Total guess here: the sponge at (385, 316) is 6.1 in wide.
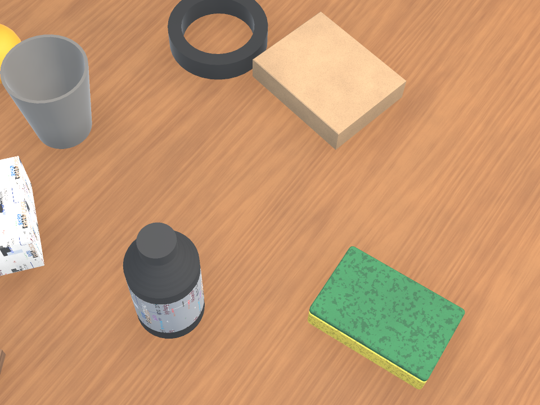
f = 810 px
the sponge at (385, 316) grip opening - 3.1 in
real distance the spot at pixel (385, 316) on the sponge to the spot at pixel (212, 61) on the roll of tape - 12.4 in
